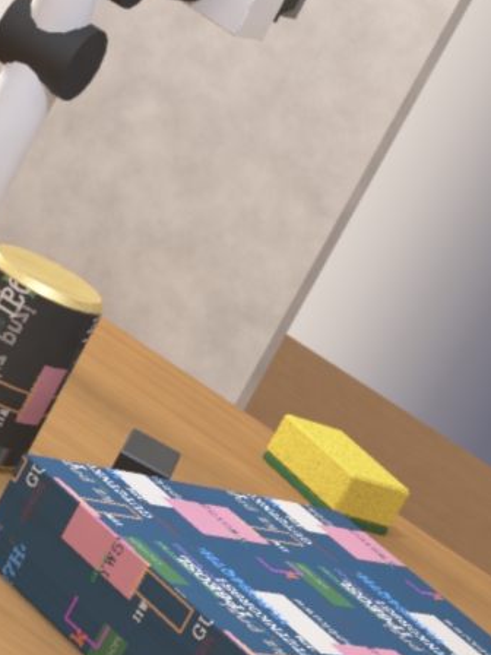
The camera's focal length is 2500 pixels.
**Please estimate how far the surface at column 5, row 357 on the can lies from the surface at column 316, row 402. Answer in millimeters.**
4474

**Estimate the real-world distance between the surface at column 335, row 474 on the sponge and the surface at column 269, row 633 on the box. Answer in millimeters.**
485

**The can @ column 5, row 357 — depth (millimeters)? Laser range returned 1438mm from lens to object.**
1438

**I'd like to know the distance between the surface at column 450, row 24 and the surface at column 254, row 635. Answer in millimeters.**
2506

